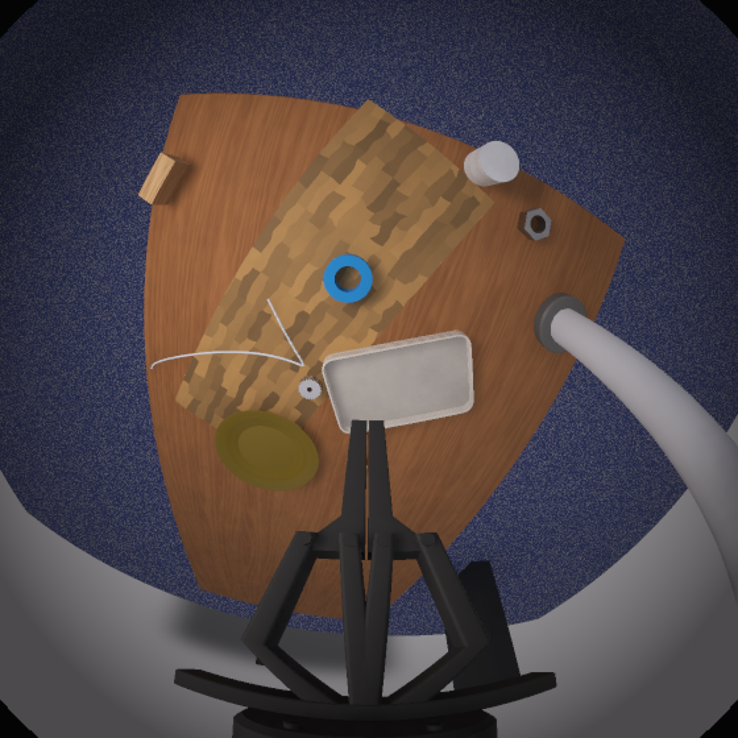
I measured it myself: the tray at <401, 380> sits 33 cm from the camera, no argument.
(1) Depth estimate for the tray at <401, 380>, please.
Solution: 33 cm, as you mentioned.
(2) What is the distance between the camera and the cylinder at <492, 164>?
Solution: The depth is 20 cm.
